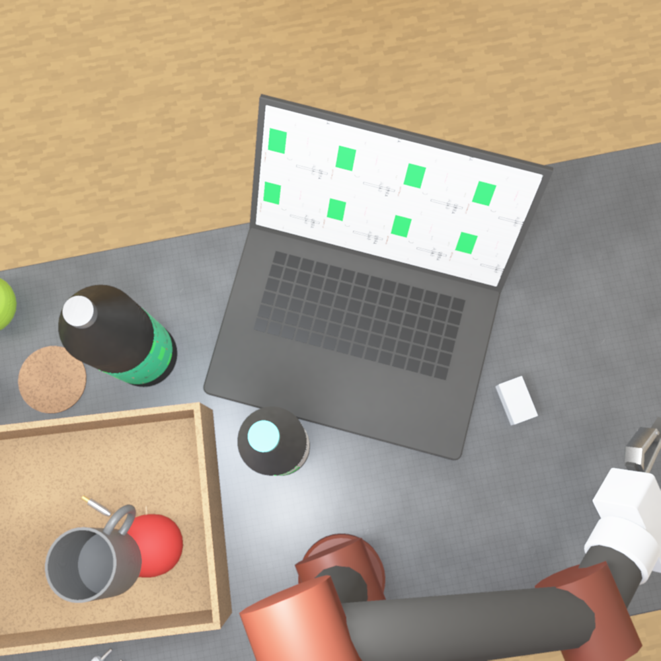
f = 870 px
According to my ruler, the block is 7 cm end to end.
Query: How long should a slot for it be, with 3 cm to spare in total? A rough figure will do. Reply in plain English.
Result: That comes to 10 cm.
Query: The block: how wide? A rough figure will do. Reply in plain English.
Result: 5 cm wide.
